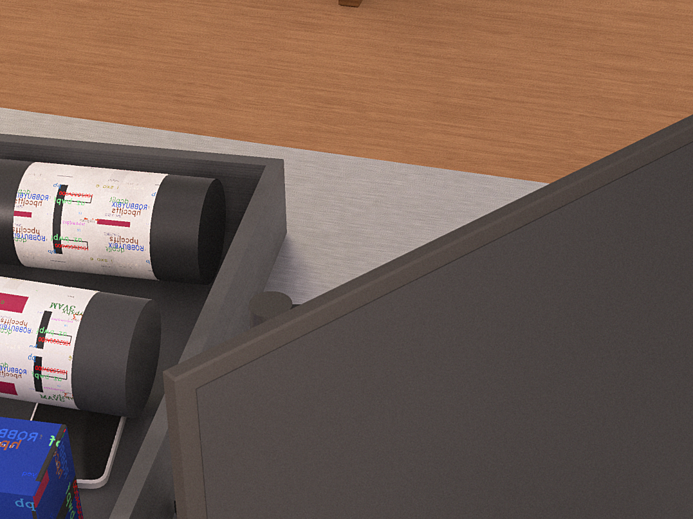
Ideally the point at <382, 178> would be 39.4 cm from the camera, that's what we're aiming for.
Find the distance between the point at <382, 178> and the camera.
~151.8 cm.

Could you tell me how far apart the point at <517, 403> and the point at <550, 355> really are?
~2.7 cm.

